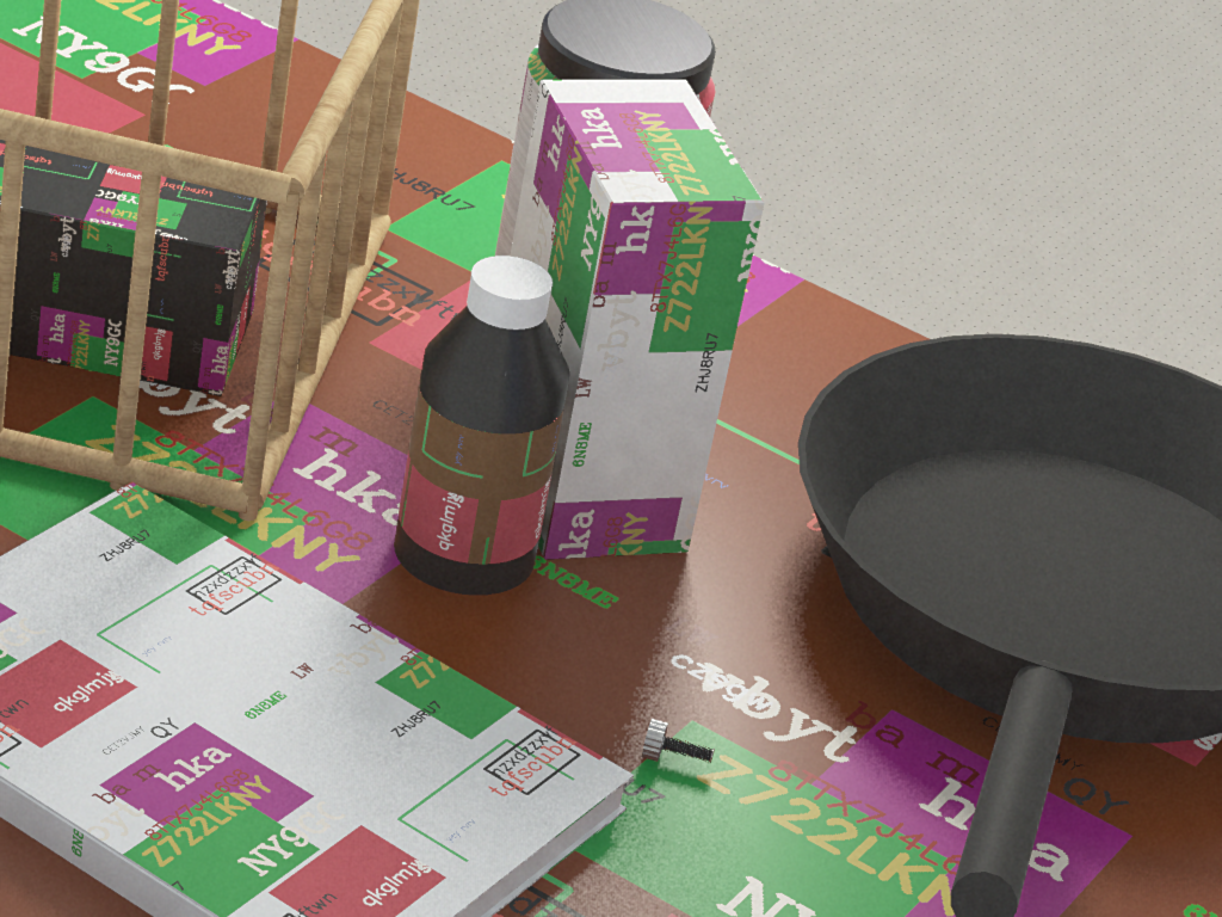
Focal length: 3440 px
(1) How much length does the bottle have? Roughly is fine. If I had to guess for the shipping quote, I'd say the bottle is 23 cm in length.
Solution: 13 cm
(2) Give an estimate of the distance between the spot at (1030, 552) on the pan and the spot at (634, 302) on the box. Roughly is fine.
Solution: 22 cm
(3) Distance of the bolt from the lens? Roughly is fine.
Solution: 124 cm
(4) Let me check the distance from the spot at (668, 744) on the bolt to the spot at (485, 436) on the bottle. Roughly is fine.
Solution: 13 cm
